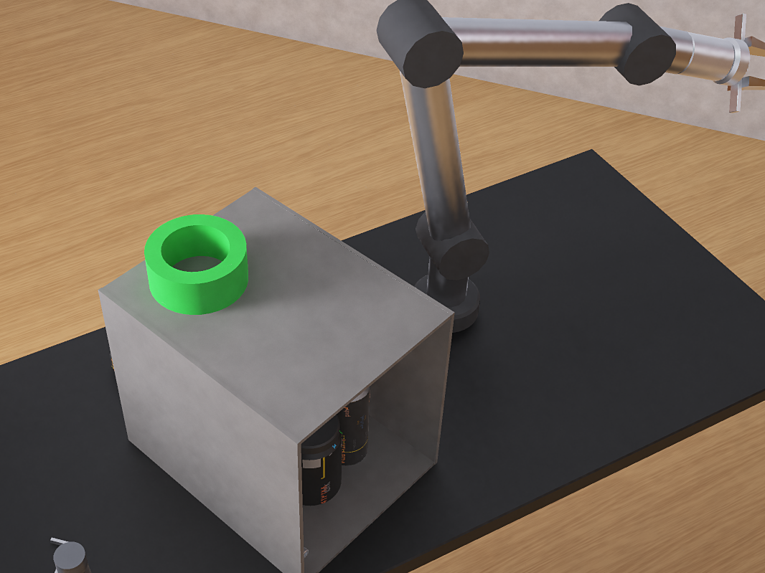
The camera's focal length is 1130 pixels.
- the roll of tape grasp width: 11 cm.
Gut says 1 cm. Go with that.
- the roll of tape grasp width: 11 cm.
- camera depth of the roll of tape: 129 cm.
